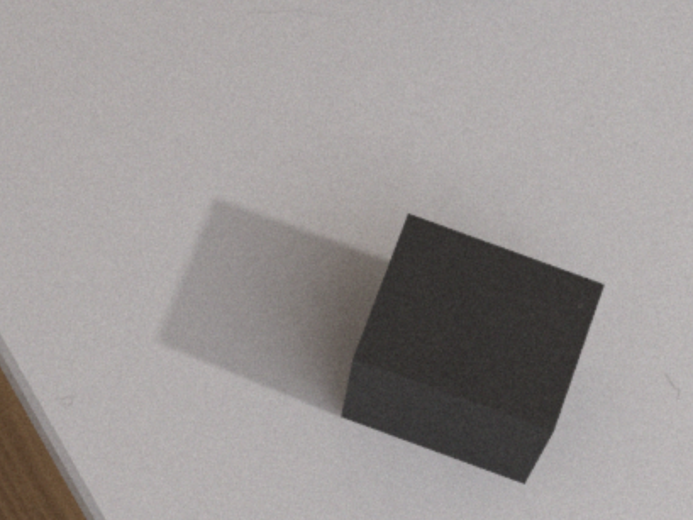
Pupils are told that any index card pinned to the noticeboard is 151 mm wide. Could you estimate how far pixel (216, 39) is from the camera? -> roughly 566 mm
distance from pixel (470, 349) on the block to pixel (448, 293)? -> roughly 13 mm
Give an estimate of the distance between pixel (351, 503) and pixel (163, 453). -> roughly 44 mm
